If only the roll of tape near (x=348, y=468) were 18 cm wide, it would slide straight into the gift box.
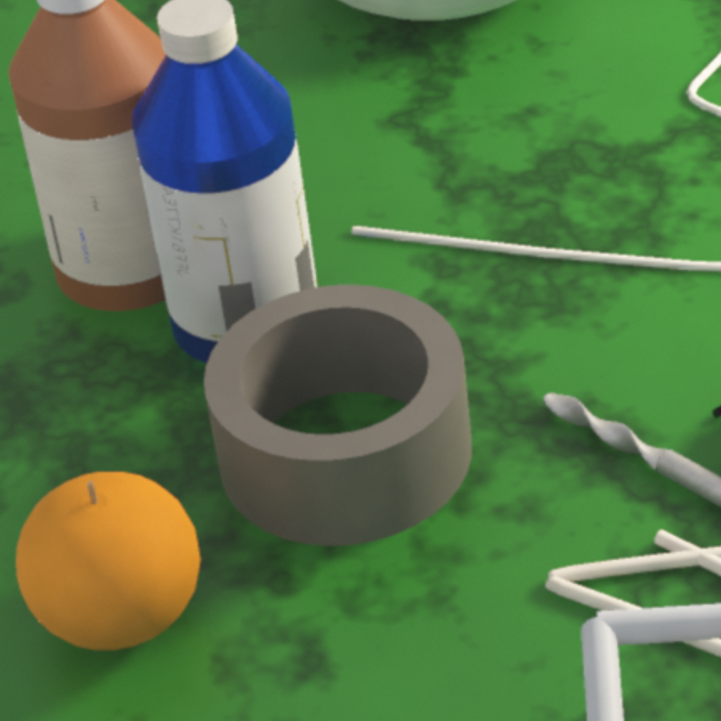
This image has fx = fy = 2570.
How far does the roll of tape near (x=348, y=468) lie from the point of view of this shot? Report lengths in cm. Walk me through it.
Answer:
True size ≈ 10.1 cm
Opposite edges: (214, 436), (466, 394)
Size in the image = √((466 − 214)² + (436 − 394)²) = 255 px
Depth = focal length × true size ÷ size in the image = 2570 × 10.1 ÷ 255 = 101.8 cm
